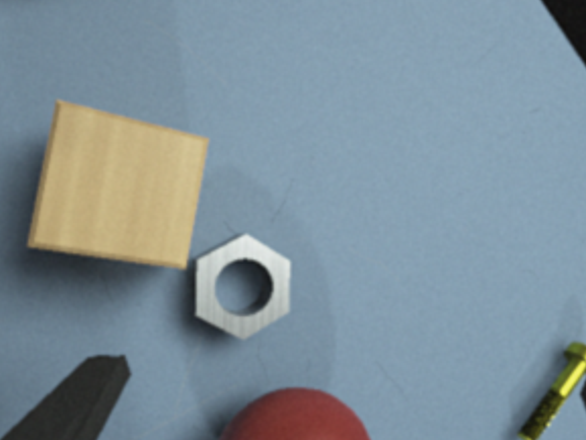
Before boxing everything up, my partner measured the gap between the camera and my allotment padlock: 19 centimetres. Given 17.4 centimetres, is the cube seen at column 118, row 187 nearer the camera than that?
Yes
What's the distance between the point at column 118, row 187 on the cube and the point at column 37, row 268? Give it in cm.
5.2 centimetres
